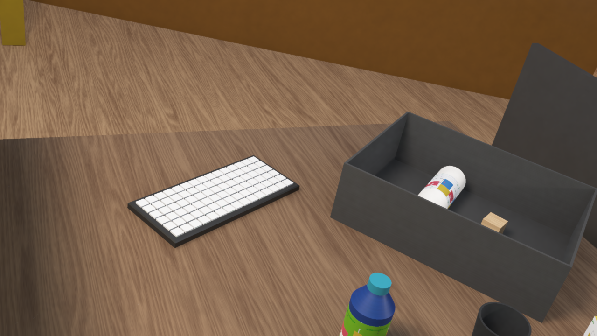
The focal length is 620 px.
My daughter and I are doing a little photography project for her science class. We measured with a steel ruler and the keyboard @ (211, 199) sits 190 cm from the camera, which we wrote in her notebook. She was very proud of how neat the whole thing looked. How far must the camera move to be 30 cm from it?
160 cm
